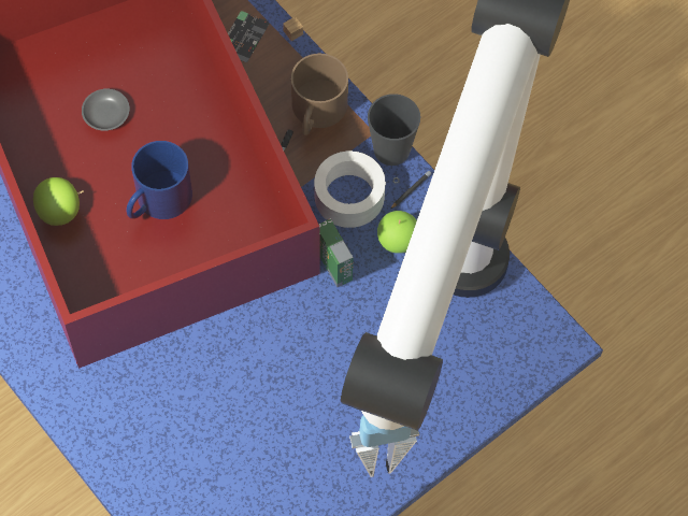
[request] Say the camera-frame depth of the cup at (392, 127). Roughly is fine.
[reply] Roughly 305 cm
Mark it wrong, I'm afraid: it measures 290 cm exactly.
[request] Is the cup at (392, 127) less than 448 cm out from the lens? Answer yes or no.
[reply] Yes
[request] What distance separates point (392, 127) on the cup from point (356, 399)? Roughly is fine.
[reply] Roughly 68 cm
